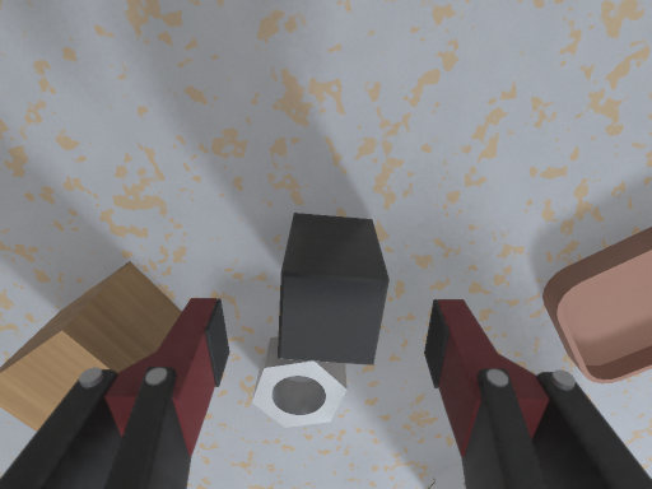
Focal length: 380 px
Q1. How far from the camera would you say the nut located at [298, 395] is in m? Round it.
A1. 0.19 metres

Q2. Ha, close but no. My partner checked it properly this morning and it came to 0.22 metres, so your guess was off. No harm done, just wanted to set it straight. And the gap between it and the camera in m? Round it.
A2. 0.22 metres

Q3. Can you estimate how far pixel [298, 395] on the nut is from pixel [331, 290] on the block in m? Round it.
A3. 0.11 metres

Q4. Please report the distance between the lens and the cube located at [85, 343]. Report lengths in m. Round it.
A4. 0.15 metres

